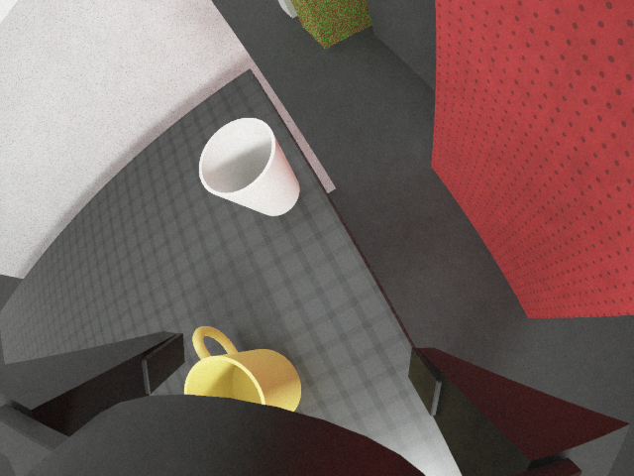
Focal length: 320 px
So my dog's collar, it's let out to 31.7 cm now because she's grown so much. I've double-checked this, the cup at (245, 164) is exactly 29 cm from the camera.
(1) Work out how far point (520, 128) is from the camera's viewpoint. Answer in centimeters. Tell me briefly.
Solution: 40.7 cm.
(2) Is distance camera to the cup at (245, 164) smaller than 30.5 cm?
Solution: yes
